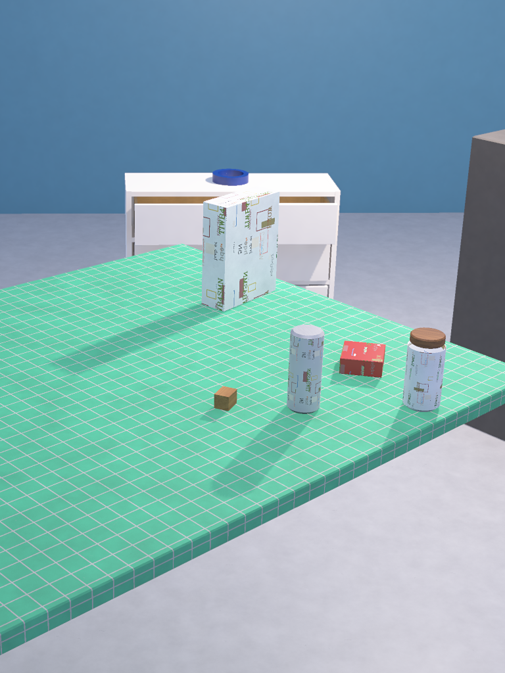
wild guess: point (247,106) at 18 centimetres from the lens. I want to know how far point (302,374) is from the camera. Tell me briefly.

It's about 174 centimetres away.

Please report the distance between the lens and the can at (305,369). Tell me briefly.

Depth: 173 centimetres.

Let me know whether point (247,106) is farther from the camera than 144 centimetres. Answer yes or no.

Yes.

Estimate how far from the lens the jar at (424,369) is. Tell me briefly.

Somewhere near 175 centimetres.

